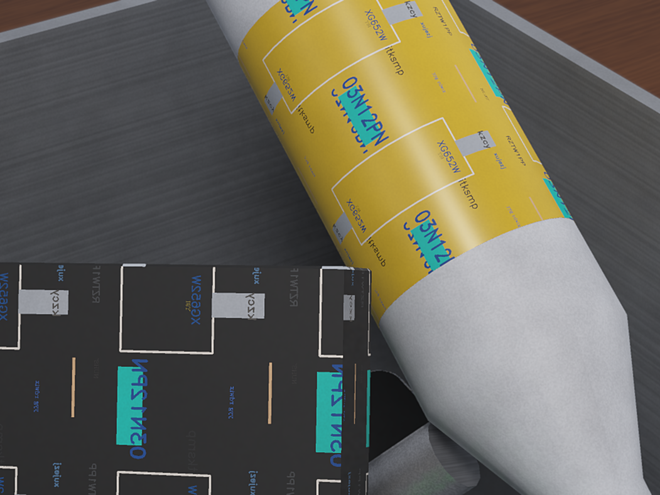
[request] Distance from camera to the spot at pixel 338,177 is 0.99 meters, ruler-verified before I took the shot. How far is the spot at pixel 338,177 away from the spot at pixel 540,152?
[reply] 0.208 meters
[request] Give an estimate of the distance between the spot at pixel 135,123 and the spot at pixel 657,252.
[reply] 0.299 meters
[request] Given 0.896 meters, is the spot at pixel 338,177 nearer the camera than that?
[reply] no
